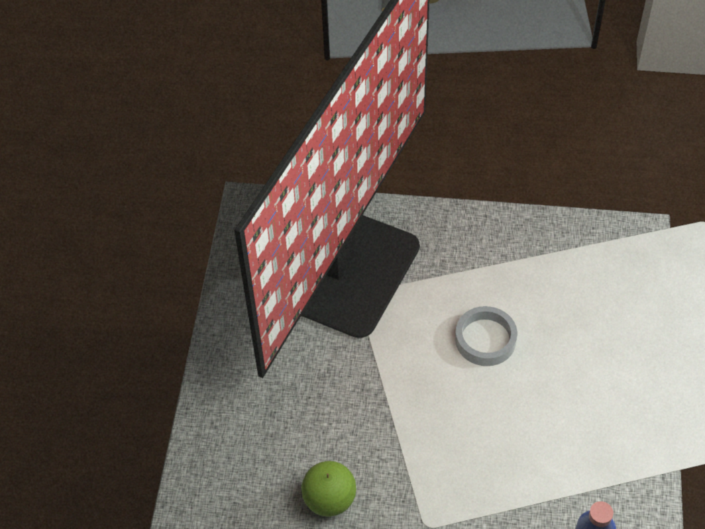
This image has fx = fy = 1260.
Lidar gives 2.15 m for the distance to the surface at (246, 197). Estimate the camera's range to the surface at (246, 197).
2.15 m
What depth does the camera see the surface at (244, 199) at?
2.15 m
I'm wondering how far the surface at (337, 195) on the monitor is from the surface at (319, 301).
0.24 m
